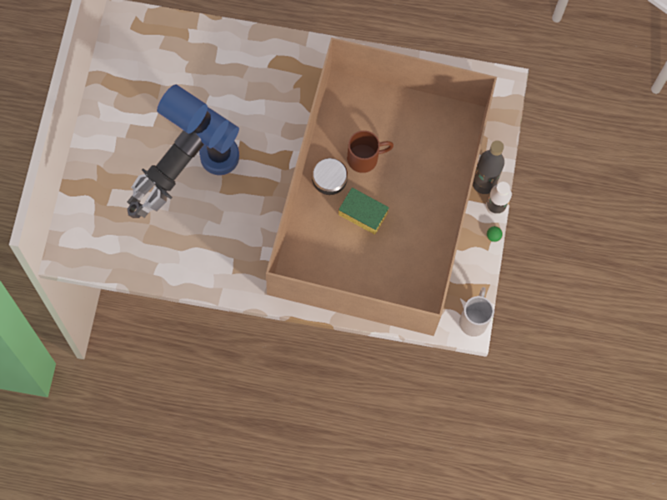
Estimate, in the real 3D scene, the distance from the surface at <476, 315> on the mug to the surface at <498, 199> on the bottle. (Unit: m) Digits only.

0.27

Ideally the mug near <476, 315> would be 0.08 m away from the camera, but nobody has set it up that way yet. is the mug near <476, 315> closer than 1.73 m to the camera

no

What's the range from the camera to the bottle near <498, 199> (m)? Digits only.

3.33

